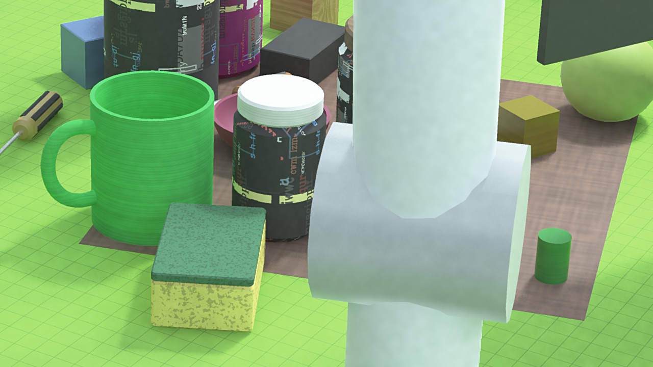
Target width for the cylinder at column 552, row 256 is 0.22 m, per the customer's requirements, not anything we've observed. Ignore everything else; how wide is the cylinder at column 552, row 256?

0.02 m

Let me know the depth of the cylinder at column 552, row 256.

1.35 m

